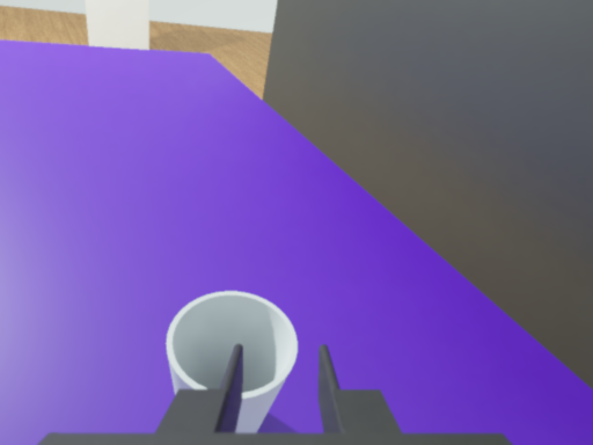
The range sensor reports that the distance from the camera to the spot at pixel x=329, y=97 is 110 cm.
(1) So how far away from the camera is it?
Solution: 110 cm
